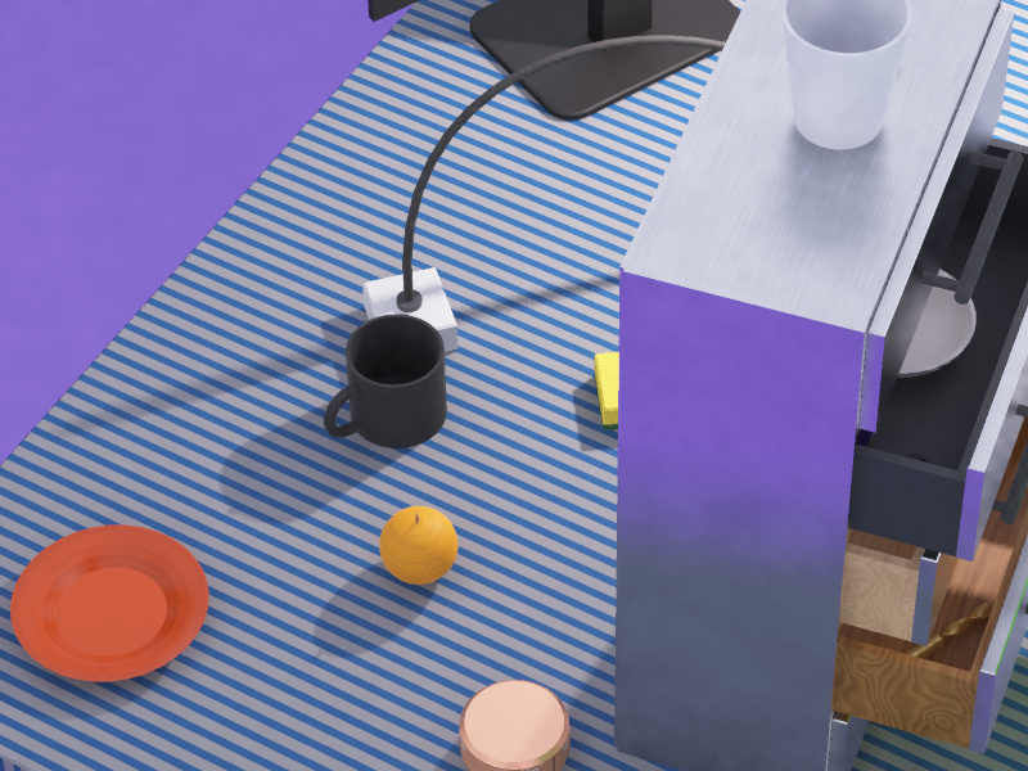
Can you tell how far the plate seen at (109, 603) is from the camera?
2.84 meters.
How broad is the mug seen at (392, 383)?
0.09 meters.
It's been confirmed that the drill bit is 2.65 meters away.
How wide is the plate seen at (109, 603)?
0.16 meters.
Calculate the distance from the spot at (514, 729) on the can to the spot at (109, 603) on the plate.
0.36 meters.
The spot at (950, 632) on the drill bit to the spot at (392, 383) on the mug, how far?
0.58 meters.
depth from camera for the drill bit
2.65 meters.
